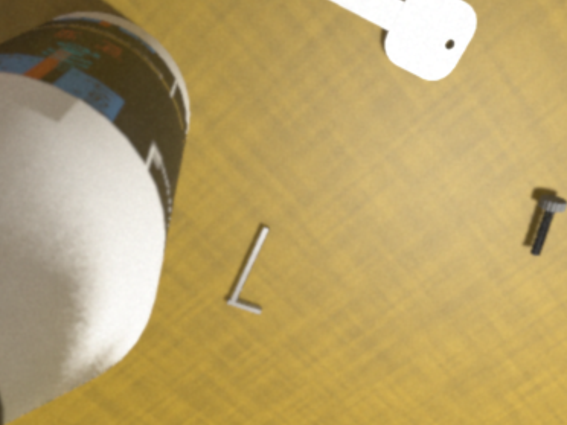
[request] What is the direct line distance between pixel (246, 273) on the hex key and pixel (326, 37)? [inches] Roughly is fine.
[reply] They're about 4 in apart.
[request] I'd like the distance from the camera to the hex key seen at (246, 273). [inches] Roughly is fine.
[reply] Roughly 9 in from the viewpoint.
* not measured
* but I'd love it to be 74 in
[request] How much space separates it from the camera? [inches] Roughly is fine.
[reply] It's 9 in away.
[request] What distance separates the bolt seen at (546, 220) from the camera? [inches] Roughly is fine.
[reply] 9 in, roughly.
